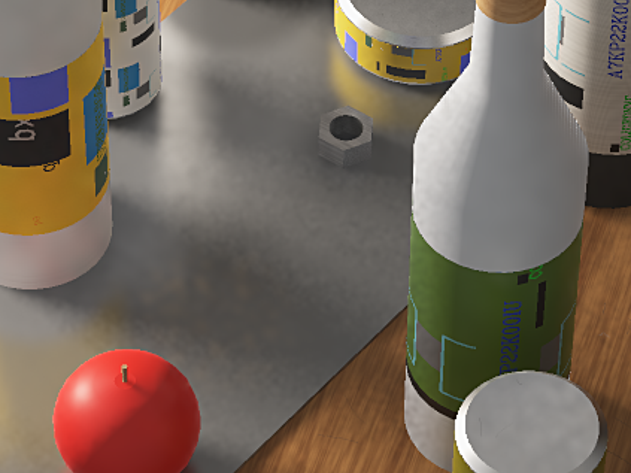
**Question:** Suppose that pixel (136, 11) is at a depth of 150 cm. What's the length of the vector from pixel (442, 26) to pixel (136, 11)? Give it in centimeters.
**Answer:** Straight line: 12 centimeters.

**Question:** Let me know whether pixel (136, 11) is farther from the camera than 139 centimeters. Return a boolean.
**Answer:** true

